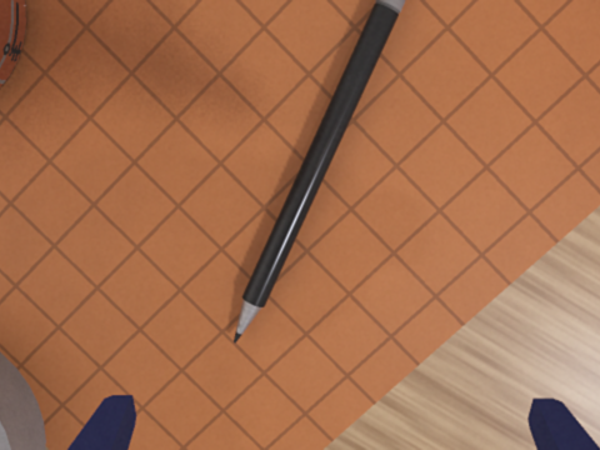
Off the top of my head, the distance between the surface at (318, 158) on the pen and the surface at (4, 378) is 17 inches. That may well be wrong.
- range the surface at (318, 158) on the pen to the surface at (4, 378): 5.8 inches.
